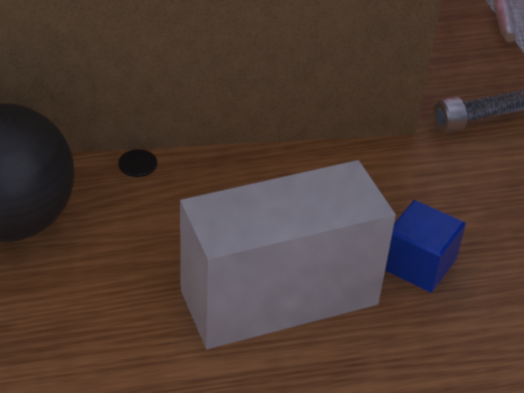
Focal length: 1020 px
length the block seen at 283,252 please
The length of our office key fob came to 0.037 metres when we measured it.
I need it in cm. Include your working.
Depth ≈ 45.3 cm
Endpoints: (181, 277), (392, 230)
Size in pixels = √((392 − 181)² + (277 − 230)²) = 216 px
Actual size = depth × size in pixels / focal length = 45.3 × 216 / 1020 = 9.6 cm
